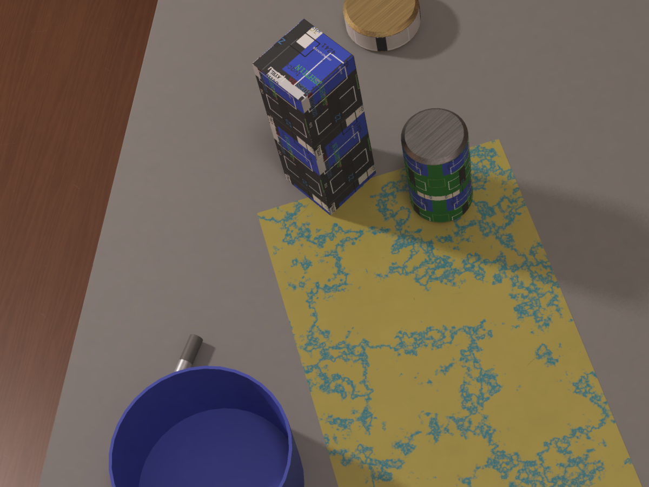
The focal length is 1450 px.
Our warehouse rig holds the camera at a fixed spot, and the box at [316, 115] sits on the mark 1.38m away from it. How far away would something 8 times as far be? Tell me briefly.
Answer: That comes to 11.04m.
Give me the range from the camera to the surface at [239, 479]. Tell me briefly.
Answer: The depth at the surface at [239, 479] is 1.4m.
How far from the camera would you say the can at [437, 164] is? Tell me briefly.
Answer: Measured from the camera, the can at [437, 164] is 1.4m away.
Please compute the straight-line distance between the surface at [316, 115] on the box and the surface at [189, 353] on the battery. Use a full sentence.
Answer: Between the surface at [316, 115] on the box and the surface at [189, 353] on the battery, the distance is 0.28m.
